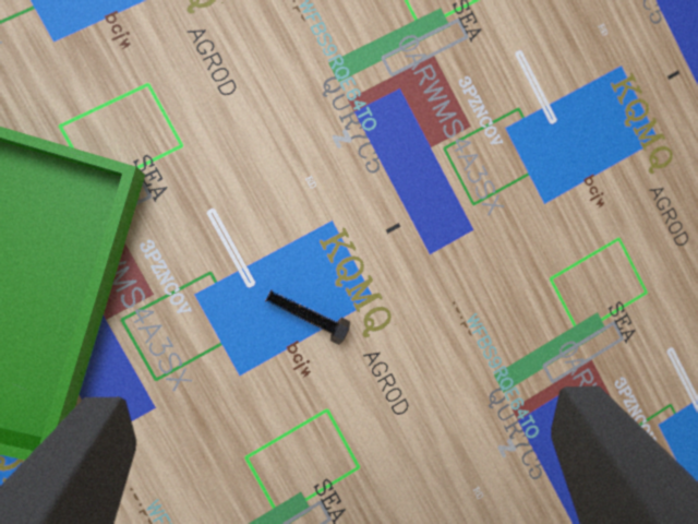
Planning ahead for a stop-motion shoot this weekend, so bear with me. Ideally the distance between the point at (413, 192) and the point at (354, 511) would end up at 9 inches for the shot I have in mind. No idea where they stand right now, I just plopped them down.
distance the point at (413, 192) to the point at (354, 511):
7.1 inches.
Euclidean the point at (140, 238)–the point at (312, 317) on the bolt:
3.9 inches.
